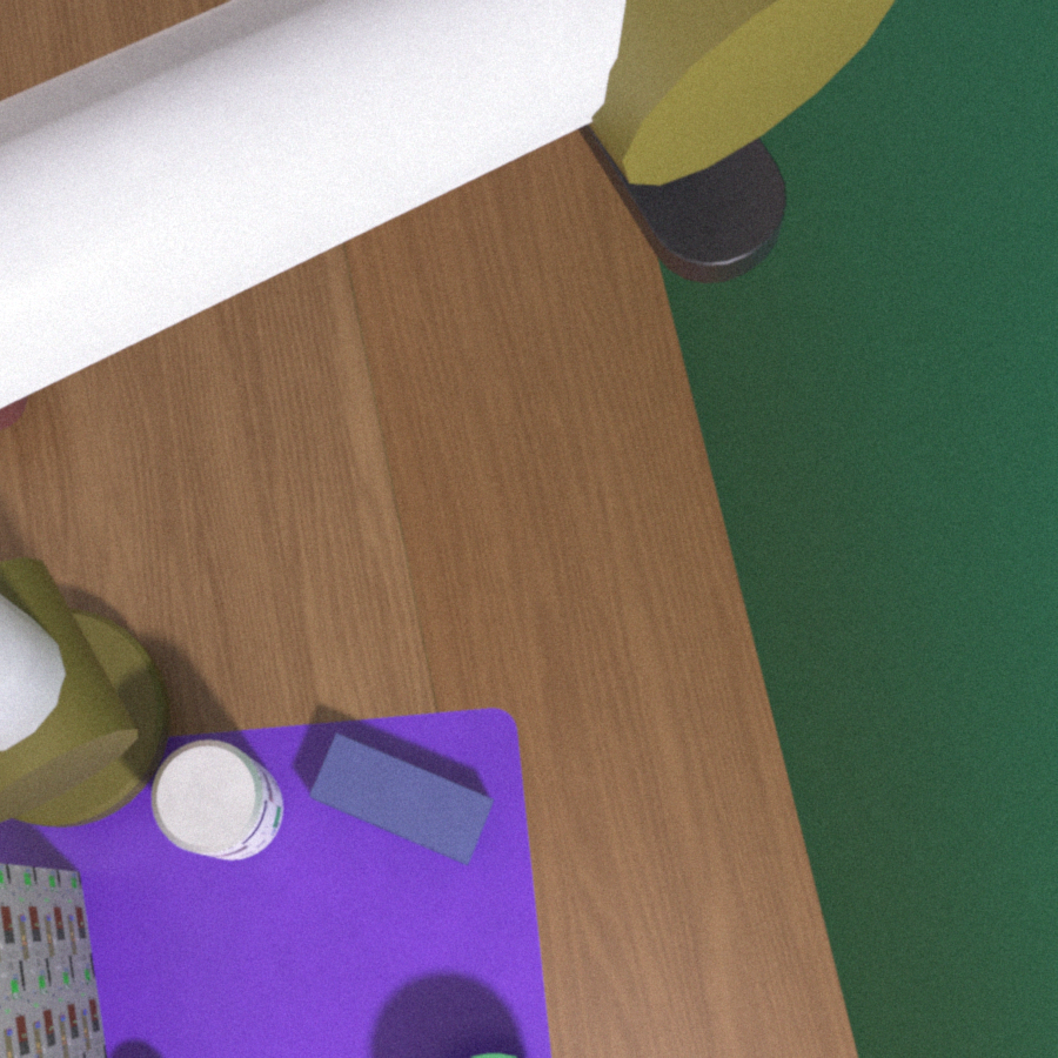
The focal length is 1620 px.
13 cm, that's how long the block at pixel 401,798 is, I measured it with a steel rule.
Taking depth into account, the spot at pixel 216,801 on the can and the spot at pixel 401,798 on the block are 16.3 cm apart.
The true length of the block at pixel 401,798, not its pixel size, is 13 cm.
